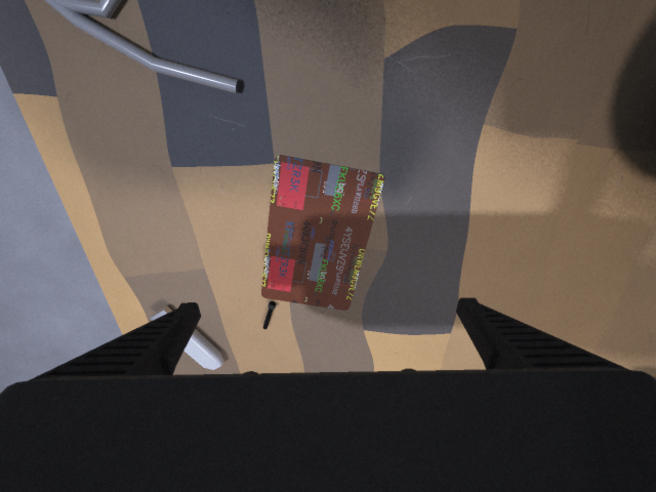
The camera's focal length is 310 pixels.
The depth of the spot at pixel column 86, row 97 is 13.9cm.
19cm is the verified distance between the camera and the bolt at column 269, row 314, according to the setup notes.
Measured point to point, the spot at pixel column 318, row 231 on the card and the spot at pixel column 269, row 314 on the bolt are 6.3cm apart.
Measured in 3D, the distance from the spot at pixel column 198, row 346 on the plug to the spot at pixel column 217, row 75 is 15.4cm.
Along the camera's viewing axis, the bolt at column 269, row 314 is 19cm out.
